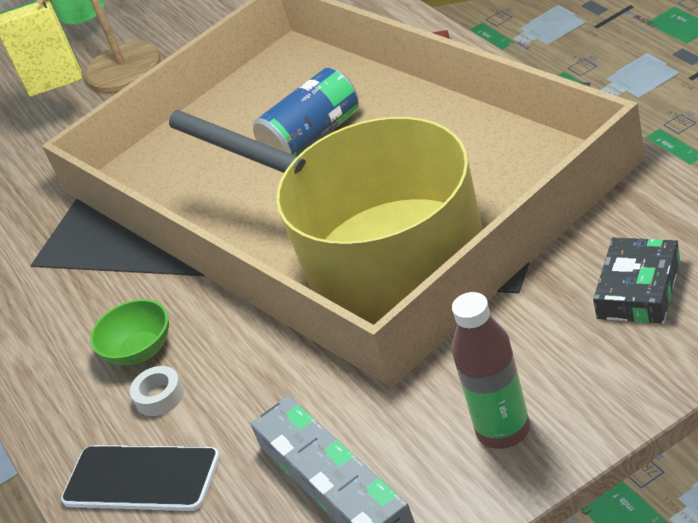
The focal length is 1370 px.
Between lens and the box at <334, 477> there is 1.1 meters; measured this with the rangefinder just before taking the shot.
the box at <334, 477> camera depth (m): 1.1
